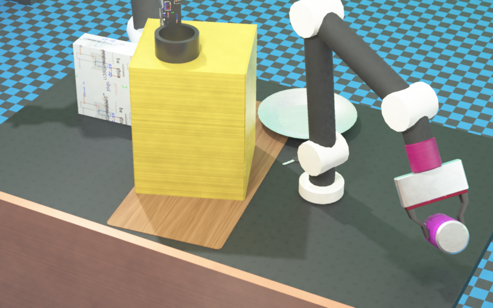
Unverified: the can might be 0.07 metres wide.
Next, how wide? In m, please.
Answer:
0.06 metres
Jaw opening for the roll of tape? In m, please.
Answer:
0.09 metres
